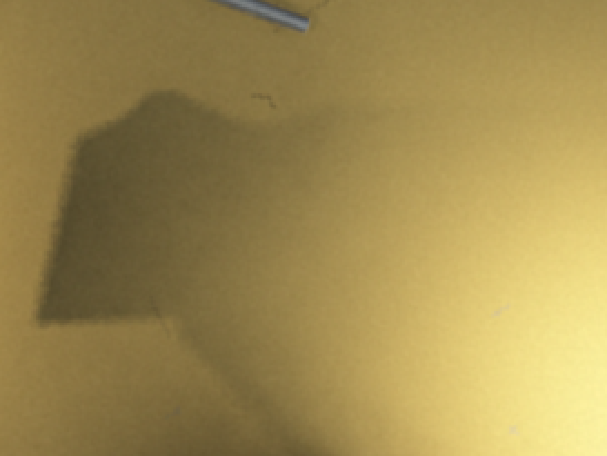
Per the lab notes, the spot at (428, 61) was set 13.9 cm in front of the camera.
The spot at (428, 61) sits 13.9 cm from the camera.
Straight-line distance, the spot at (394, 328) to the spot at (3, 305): 5.6 cm.
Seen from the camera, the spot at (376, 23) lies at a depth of 13.7 cm.
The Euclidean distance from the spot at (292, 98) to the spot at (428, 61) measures 2.1 cm.
